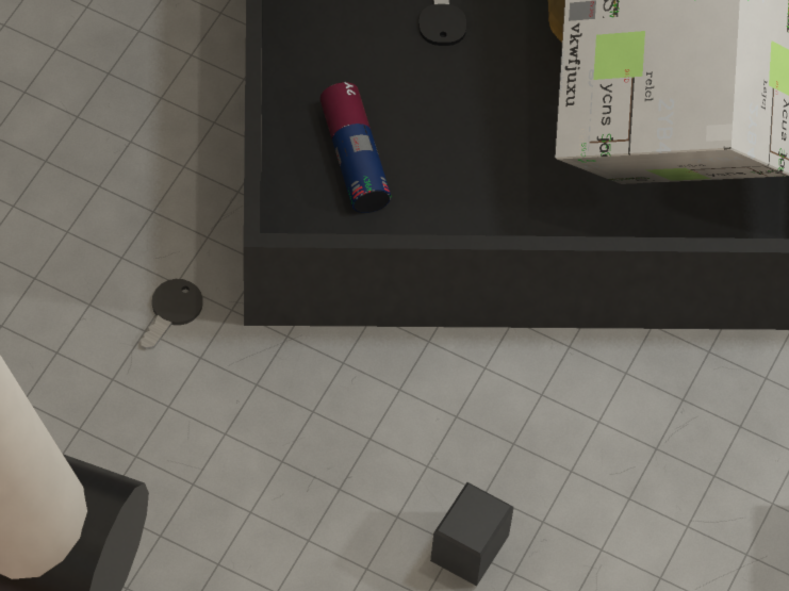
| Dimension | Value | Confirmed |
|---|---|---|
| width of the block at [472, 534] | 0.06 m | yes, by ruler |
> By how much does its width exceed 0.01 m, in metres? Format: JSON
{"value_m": 0.05}
